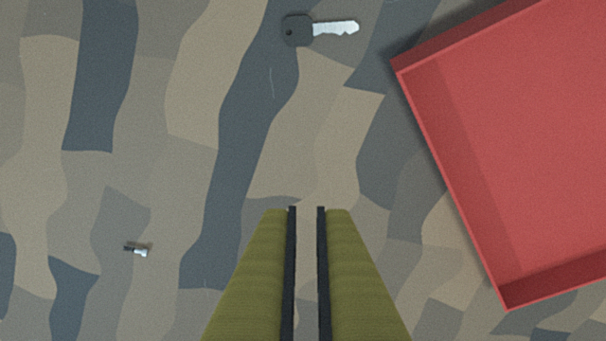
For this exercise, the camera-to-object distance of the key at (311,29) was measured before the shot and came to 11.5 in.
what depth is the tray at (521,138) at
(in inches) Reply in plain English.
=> Relative to the camera, the tray at (521,138) sits at a depth of 12.8 in.
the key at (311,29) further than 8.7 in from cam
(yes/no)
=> Yes
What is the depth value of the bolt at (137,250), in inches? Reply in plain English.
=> Measured from the camera, the bolt at (137,250) is 14.9 in away.
